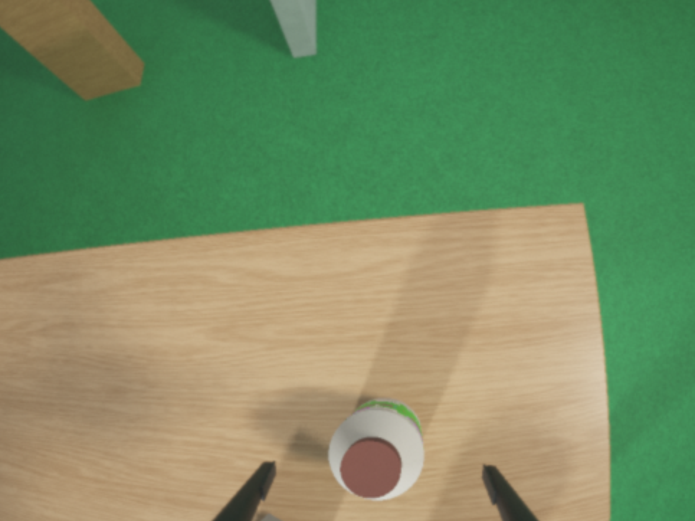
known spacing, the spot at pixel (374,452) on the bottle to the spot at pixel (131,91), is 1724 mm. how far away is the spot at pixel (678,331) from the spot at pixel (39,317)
1461 mm
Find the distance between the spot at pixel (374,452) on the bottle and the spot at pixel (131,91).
1724 mm
